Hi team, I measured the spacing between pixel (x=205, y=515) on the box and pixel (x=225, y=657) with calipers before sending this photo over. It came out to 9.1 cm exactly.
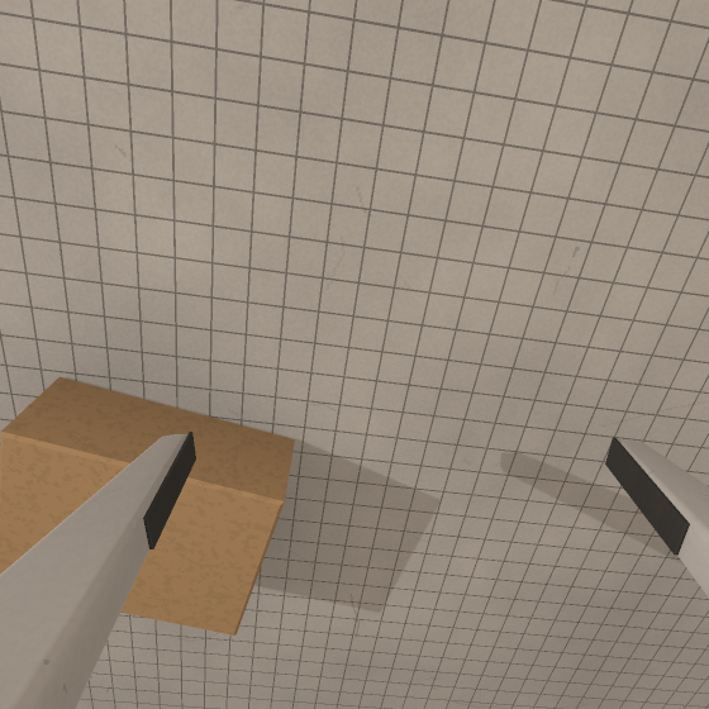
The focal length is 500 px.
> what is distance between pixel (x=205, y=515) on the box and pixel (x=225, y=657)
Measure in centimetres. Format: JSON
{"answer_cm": 9.1}
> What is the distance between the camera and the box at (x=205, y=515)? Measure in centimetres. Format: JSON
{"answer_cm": 10.8}
